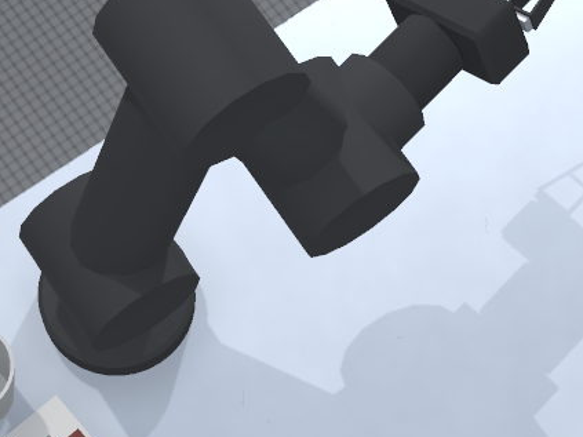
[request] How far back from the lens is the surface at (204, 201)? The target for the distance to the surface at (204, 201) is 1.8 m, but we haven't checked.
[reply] Close to 1.53 m.
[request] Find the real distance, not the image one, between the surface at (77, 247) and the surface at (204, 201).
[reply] Approximately 0.22 m.
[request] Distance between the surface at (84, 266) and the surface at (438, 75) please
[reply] ~0.3 m
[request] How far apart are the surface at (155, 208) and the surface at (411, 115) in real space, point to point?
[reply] I get 0.2 m.
